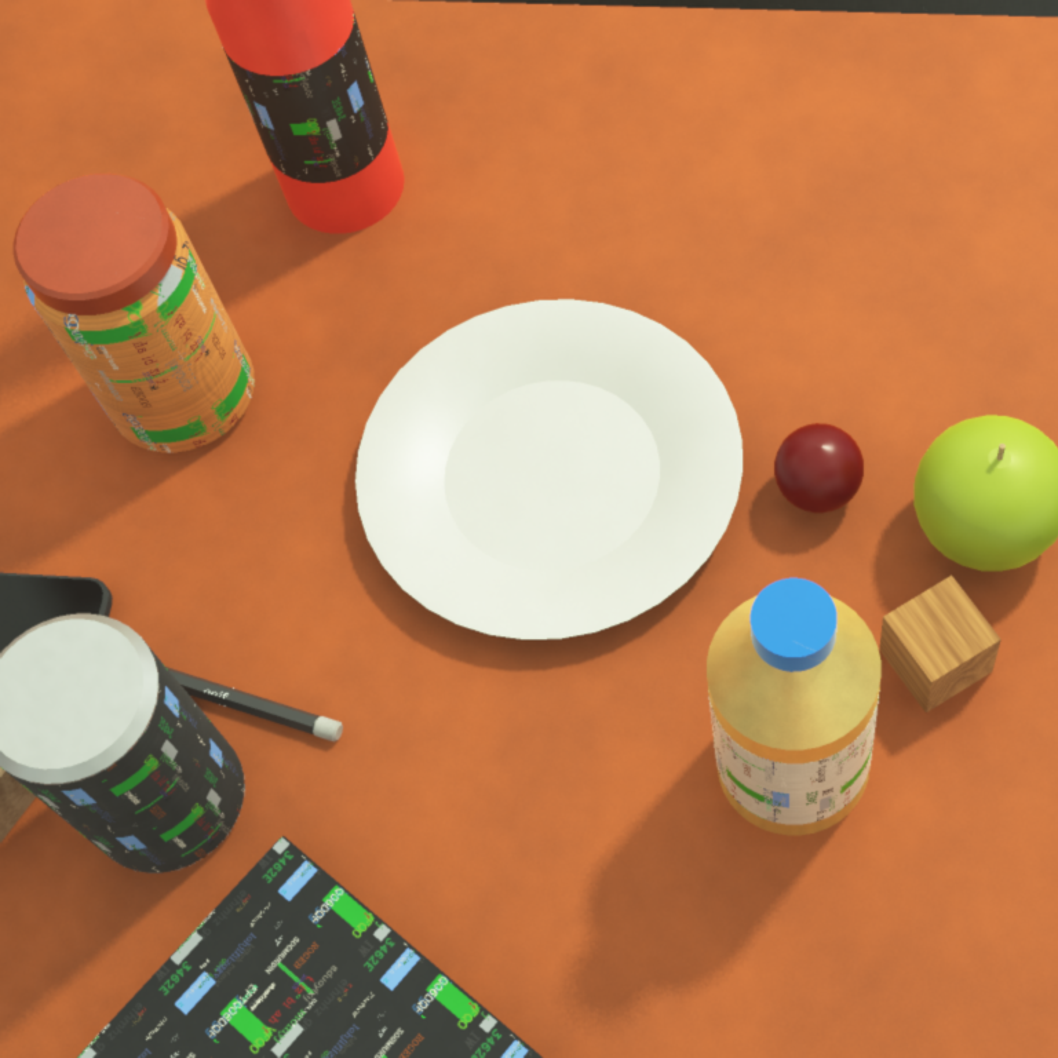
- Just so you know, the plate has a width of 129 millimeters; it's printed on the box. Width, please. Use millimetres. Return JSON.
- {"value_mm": 129}
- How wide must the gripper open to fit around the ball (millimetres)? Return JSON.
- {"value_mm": 28}
